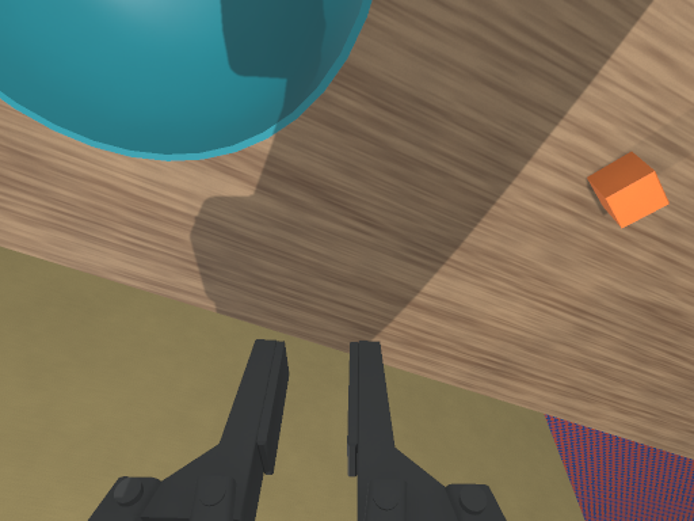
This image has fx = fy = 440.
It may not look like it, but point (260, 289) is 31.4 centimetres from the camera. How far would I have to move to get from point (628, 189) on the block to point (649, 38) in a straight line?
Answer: 7.3 centimetres
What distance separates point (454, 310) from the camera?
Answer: 32.5 centimetres
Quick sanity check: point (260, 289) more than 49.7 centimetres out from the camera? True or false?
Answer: False
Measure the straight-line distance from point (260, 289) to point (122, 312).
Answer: 40.2 centimetres
